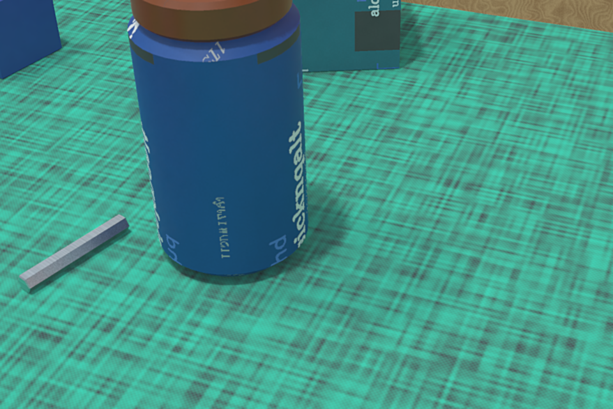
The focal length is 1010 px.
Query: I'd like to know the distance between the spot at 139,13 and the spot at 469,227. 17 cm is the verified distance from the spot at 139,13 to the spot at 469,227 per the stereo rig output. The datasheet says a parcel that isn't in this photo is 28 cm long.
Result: Straight line: 17 cm.
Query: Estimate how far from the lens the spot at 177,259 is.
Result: 41 cm from the camera.
